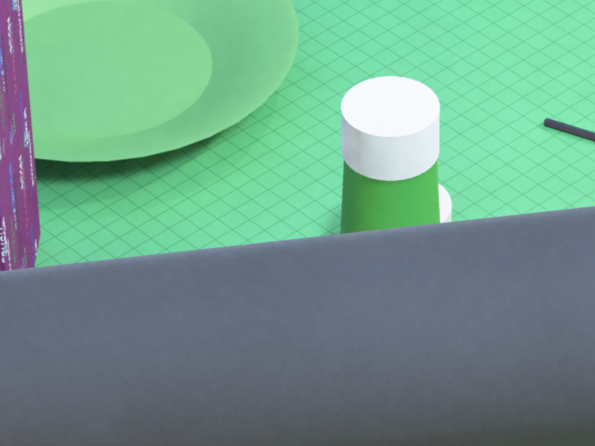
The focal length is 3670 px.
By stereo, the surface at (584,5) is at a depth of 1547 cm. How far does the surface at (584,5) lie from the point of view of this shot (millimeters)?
1547 cm can't be right. It looks like about 1547 mm.
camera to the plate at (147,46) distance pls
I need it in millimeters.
approximately 1523 mm
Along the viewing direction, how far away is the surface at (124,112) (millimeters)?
approximately 1489 mm
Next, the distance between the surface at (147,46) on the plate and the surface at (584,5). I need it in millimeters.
approximately 185 mm
